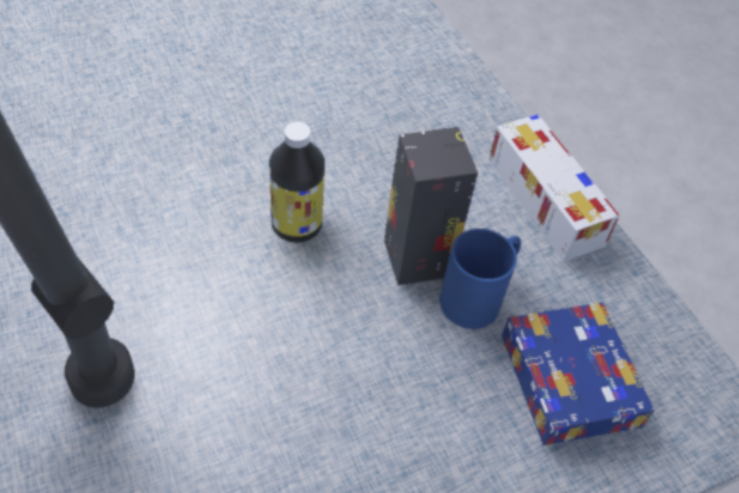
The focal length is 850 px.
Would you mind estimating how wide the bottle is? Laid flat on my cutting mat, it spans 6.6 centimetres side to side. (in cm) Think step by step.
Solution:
True size ≈ 6.6 cm (your figure)
There's nothing to calculate: the width is 6.6 cm.
